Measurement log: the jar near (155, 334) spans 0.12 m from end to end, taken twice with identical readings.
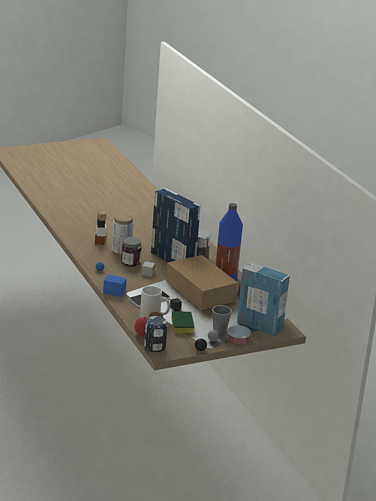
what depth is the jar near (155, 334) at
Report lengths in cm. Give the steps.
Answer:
Physical span ≈ 12.0 cm (from the question)
Opposite edges: (154, 352), (157, 316)
Span in the image = sqrt((157 - 154)^2 + (352 - 316)^2) = 36 px
Focal length ≈ 1170 px
Distance from the camera = focal length * physical span / span in the image = 1170 * 12.0 / 36 = 390.0 cm
